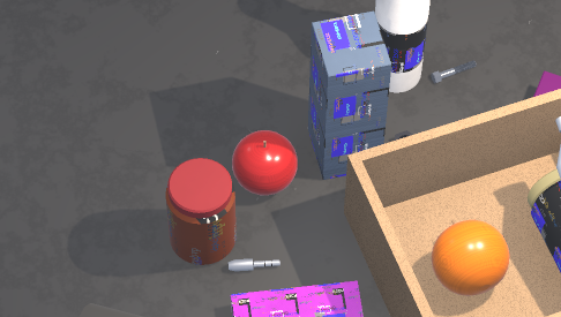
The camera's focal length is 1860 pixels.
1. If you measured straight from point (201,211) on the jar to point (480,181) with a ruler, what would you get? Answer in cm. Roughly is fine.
35
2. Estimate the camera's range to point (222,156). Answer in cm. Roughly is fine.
212
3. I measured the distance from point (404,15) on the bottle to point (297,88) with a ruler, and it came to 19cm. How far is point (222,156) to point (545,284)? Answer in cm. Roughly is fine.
40
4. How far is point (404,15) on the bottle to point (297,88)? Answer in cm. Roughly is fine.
19
